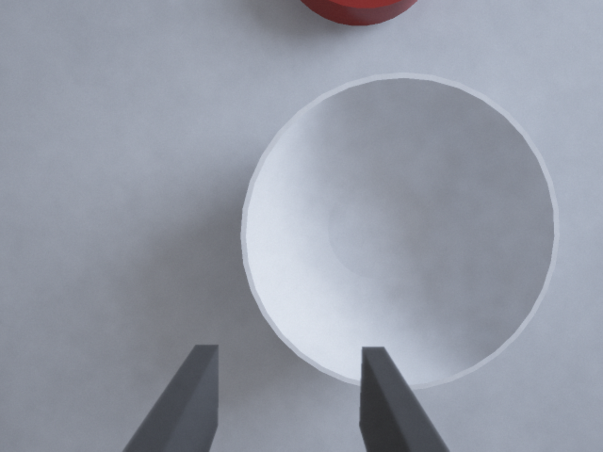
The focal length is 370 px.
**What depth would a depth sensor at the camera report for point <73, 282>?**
269 millimetres

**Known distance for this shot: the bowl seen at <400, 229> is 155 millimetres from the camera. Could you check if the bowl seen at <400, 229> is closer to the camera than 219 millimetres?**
yes

